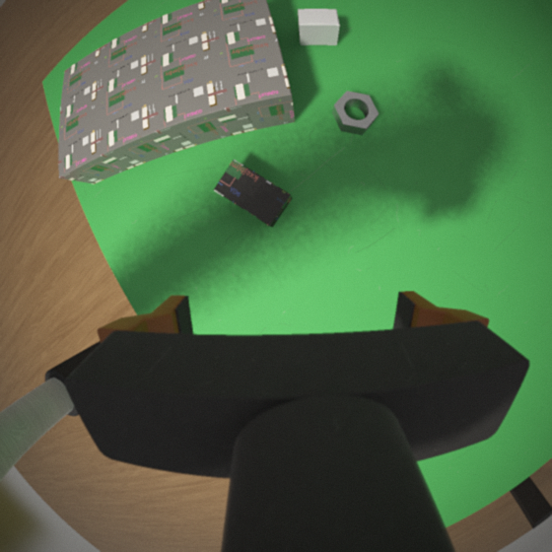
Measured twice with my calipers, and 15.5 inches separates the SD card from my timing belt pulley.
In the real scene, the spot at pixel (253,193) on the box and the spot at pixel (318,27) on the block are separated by 7.7 inches, point to point.
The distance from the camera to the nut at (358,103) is 9.1 inches.
